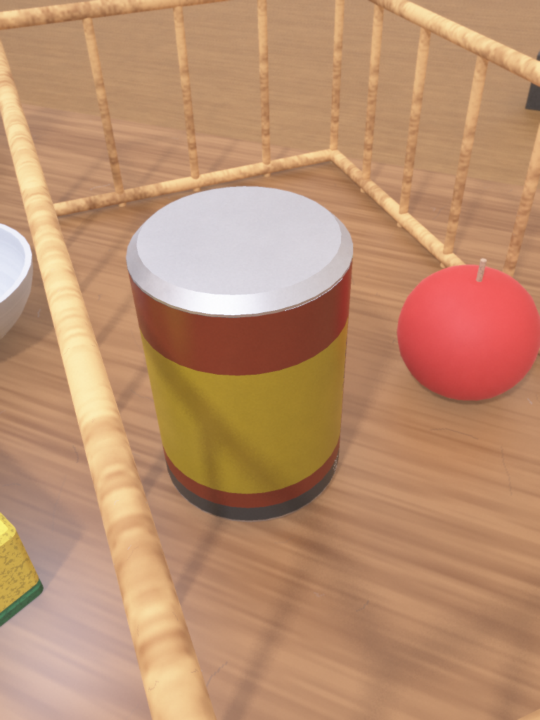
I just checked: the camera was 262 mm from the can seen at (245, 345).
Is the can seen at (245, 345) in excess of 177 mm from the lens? yes
